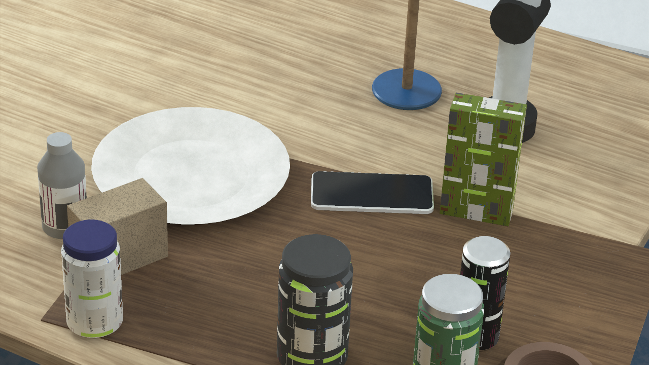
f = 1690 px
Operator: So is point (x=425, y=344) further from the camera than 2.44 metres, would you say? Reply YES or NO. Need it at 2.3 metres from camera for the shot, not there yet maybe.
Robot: NO
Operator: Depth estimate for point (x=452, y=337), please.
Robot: 1.83 metres
